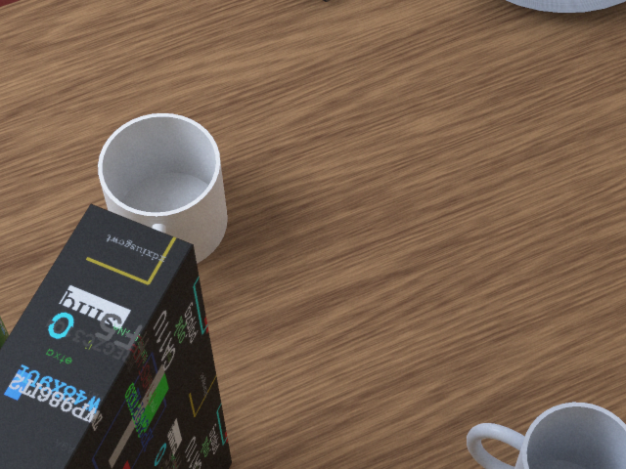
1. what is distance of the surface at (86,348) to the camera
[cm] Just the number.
67.2
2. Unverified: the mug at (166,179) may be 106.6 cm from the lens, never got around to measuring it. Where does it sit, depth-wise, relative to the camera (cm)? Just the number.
109
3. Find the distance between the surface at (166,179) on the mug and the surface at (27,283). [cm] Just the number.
13.5
